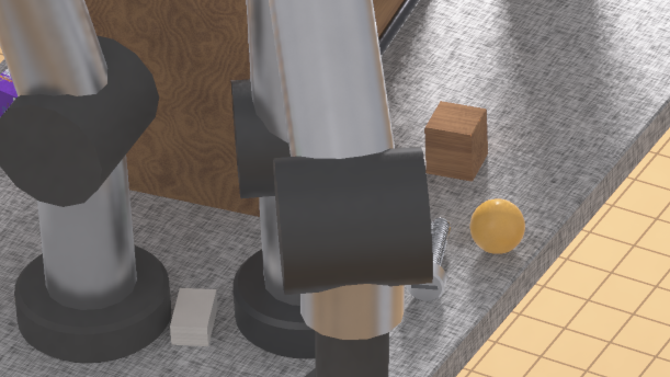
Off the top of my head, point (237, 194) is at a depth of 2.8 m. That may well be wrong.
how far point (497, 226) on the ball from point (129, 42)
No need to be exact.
About 0.3 m apart.
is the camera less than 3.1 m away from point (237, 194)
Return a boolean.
False
